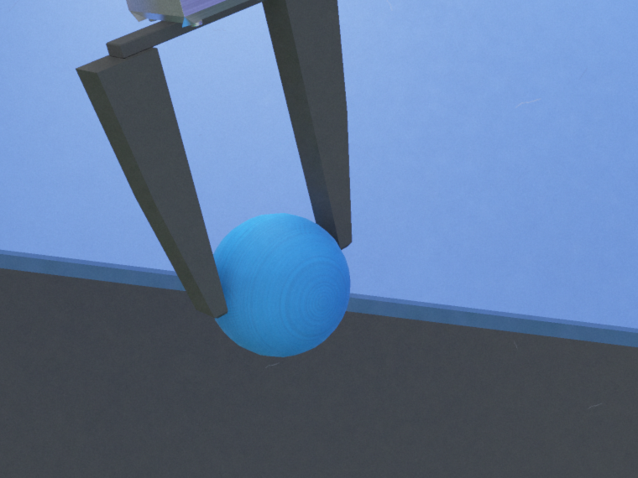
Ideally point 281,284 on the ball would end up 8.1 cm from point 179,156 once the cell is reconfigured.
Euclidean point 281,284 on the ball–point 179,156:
7.3 cm
